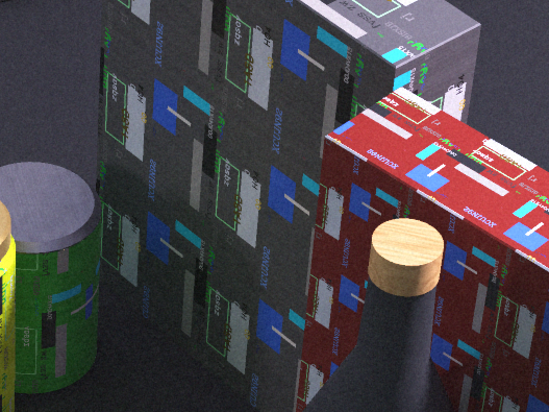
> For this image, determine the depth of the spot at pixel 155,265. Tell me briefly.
Somewhere near 1.5 m.
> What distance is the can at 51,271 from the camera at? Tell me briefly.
1.4 m, roughly.
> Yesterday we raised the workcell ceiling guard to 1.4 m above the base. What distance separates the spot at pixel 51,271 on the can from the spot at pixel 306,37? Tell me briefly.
The distance is about 0.2 m.
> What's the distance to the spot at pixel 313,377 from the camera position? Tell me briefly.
About 1.3 m.
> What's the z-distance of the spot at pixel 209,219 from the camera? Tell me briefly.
It's about 1.4 m away.
